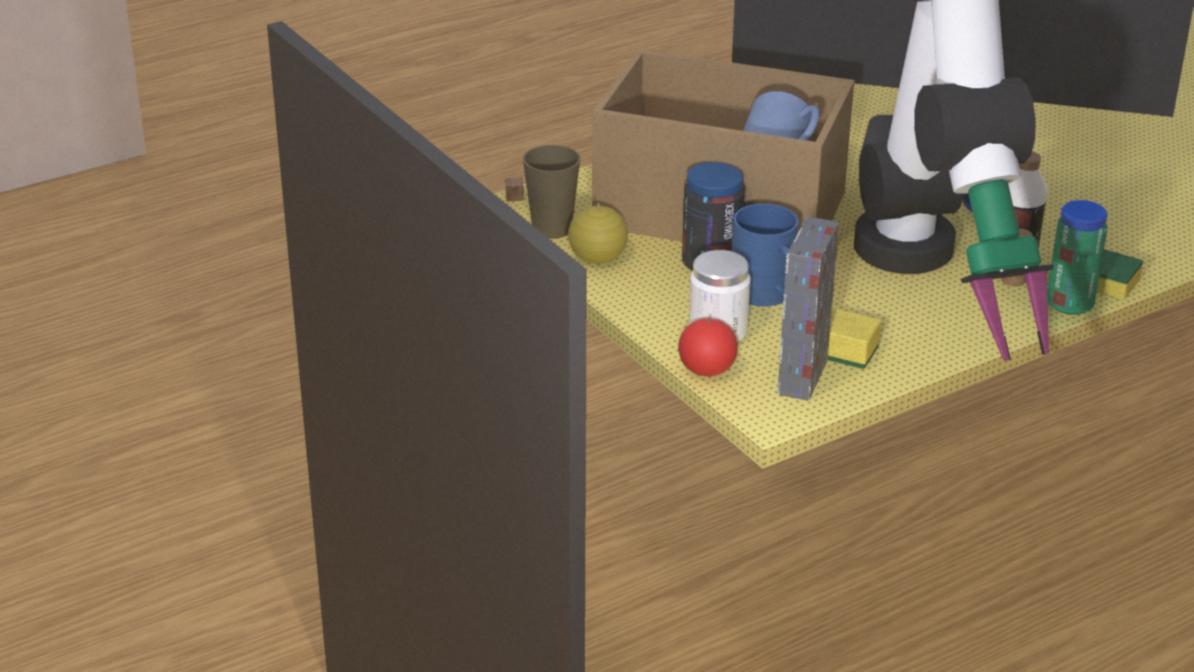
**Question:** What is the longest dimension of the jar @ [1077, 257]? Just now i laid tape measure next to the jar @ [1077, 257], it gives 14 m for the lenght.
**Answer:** It looks closer to 14 centimetres, so I'd double-check that 14 m.

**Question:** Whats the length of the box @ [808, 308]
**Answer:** 21 centimetres

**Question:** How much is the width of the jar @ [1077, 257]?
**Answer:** 6 centimetres

